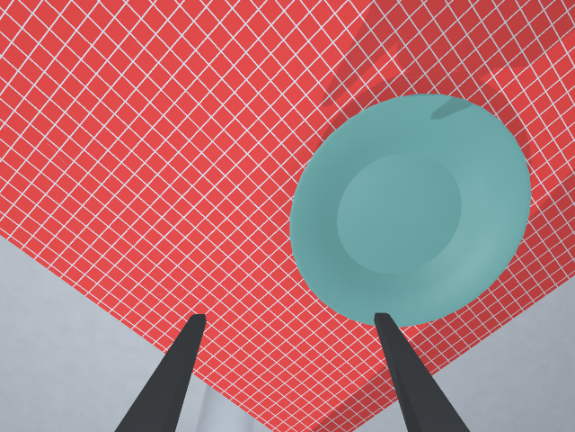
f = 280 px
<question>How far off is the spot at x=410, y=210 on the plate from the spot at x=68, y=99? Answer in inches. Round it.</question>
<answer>10 in</answer>
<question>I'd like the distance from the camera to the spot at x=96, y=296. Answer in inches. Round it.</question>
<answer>9 in</answer>
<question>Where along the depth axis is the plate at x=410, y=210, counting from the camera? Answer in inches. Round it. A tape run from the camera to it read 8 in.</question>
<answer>8 in</answer>
